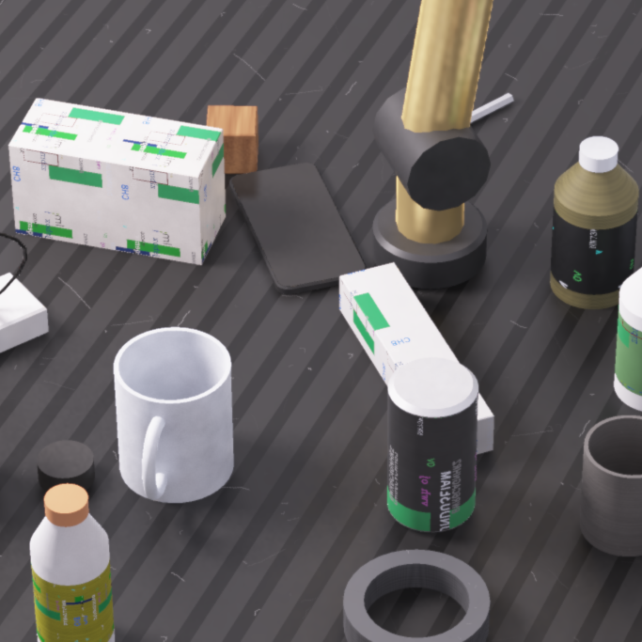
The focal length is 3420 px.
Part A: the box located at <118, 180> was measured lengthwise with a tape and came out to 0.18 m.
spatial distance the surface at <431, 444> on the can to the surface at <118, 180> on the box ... 0.43 m
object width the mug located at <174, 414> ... 0.09 m
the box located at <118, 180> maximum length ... 0.18 m
